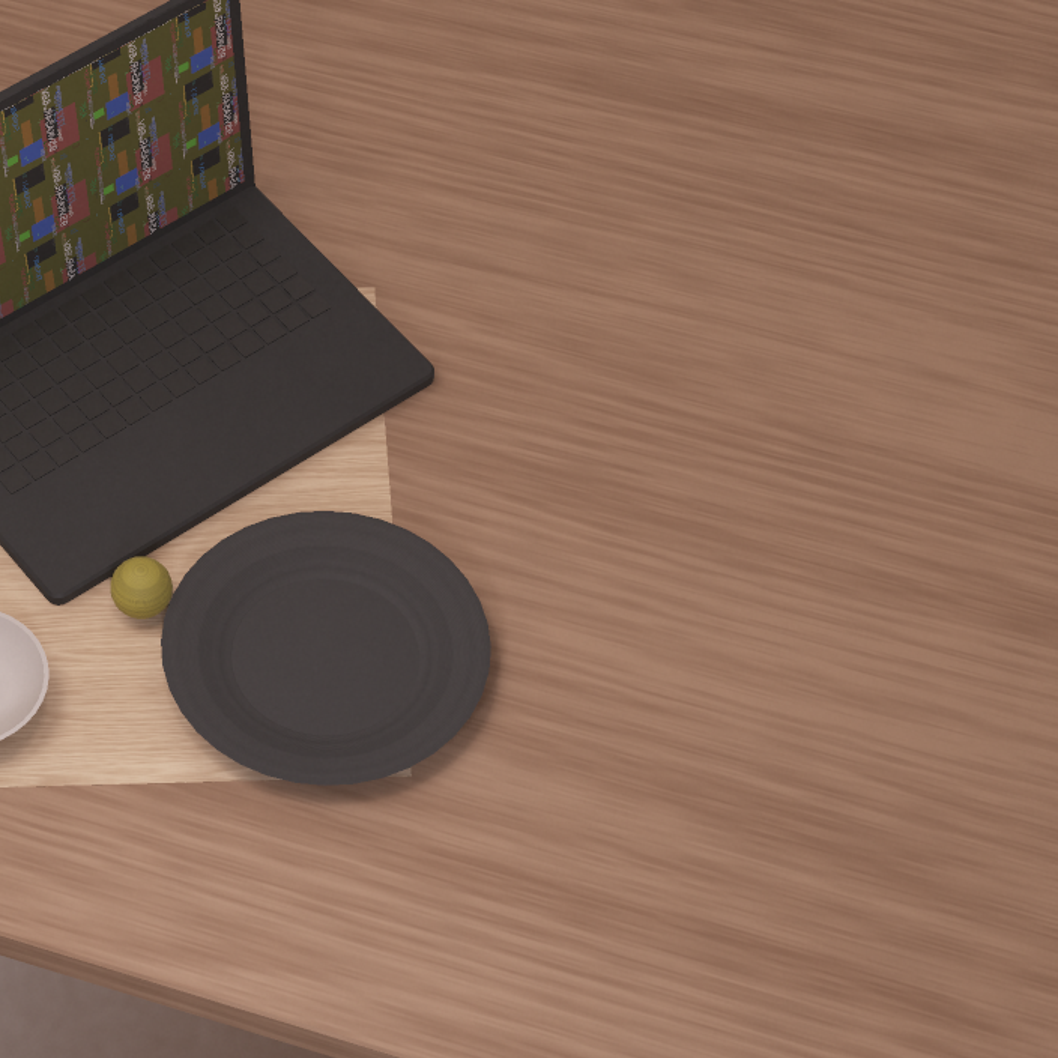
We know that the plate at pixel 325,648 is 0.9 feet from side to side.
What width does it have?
0.9 feet
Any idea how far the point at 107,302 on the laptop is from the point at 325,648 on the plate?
1.4 feet
